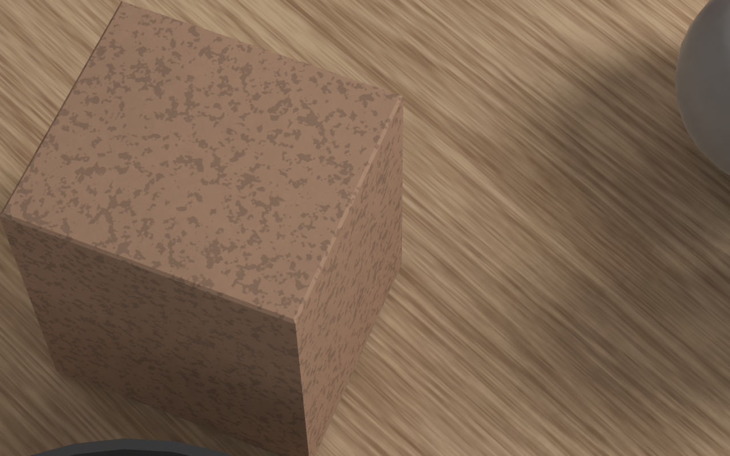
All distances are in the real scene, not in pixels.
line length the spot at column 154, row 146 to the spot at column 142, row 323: 4.9 cm.
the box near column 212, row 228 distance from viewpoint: 48.6 cm.
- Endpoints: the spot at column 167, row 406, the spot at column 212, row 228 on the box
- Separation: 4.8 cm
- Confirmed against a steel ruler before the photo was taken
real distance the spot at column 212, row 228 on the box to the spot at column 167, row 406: 4.8 cm.
